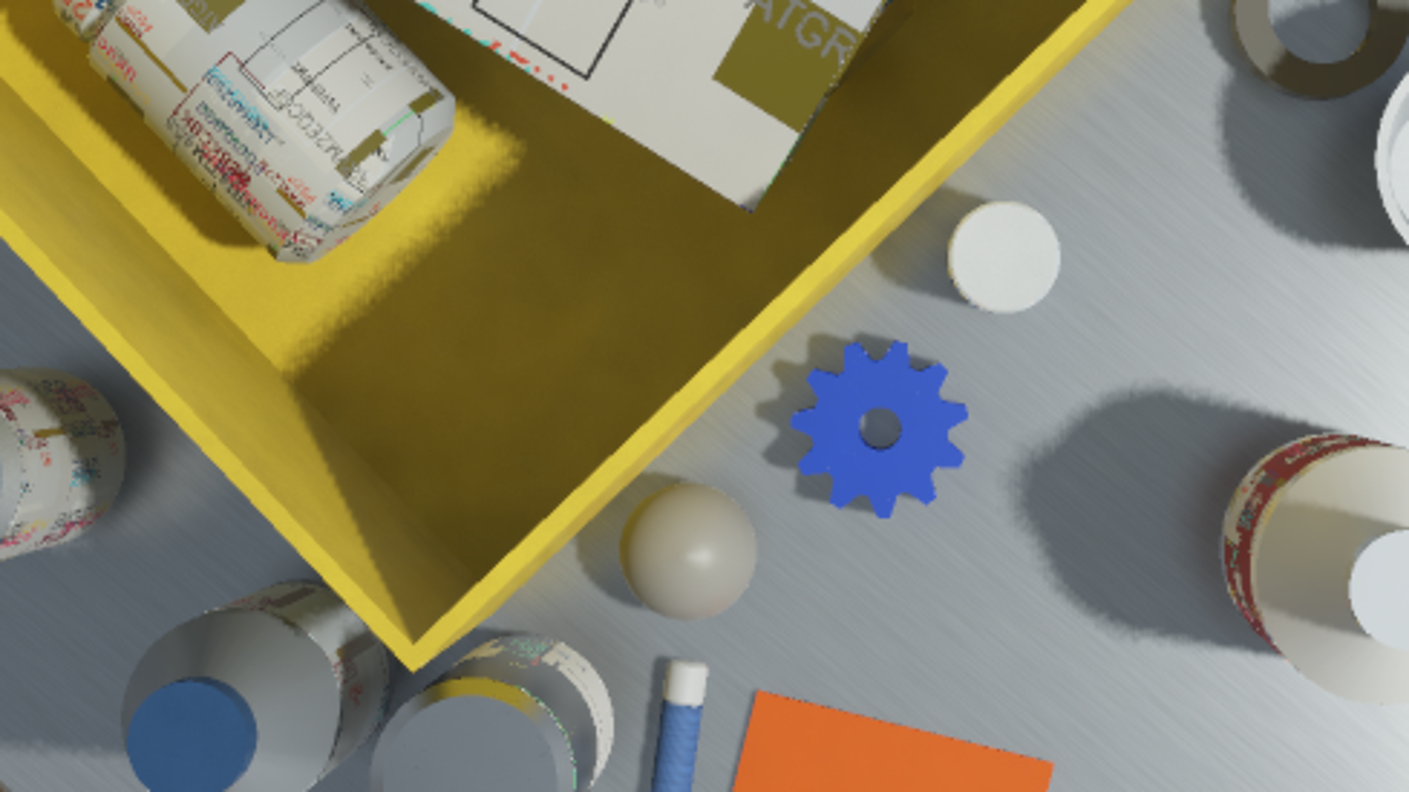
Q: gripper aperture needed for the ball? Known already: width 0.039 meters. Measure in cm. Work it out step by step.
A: Physical size = 3.9 cm (as stated)
So the width is 3.9 cm.
